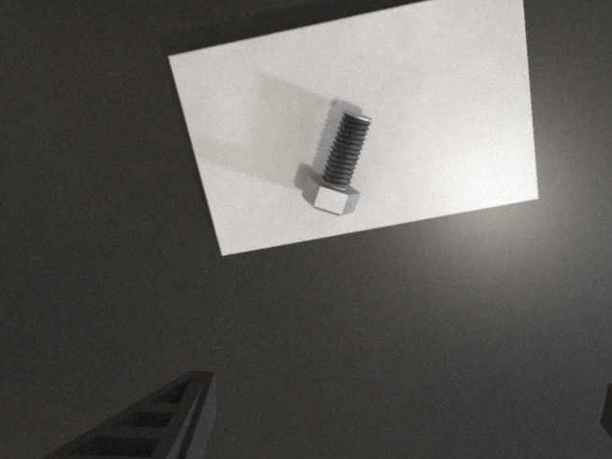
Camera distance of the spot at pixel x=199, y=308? 43.6cm.
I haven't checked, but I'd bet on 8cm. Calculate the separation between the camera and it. 43.6cm.
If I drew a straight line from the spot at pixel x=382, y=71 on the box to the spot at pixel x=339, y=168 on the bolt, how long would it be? 6.7cm.
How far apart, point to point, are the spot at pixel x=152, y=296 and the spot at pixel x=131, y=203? 7.9cm.
